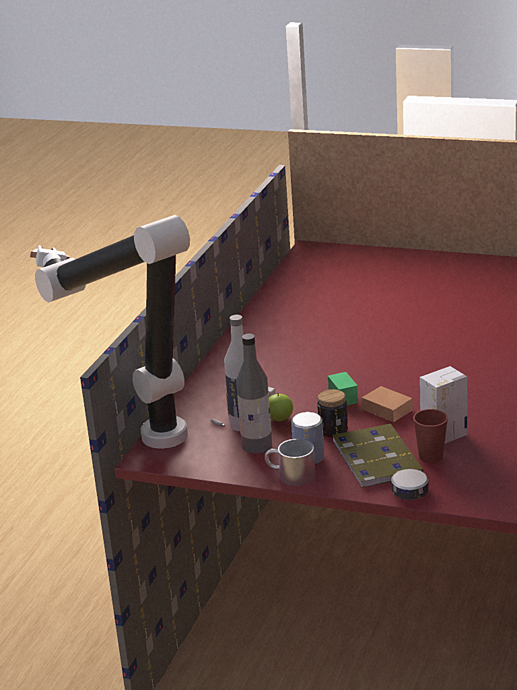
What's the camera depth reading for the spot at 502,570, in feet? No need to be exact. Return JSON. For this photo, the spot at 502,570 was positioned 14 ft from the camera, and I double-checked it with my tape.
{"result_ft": 14}

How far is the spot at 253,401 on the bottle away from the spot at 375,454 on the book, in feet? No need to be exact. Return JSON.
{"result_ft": 1}

